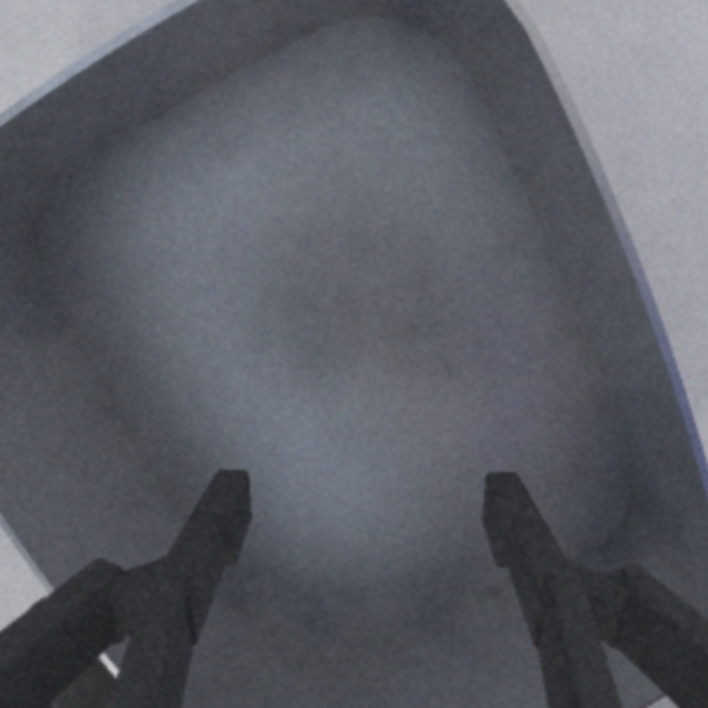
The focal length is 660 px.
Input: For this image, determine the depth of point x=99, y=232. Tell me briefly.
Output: 226 mm or so.
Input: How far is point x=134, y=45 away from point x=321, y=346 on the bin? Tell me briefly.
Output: Somewhere around 128 mm.
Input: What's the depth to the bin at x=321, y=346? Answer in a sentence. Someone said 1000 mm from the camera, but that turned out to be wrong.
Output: I'd estimate 235 mm.
